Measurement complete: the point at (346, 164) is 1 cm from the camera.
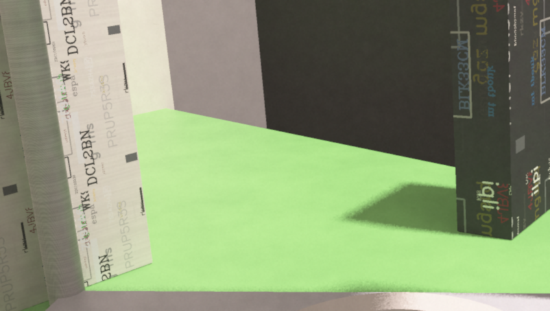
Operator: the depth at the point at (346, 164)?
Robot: That 1 cm doesn't fit this picture. I'd estimate 75 cm.
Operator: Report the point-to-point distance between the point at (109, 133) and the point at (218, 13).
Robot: About 328 cm, straight-line.
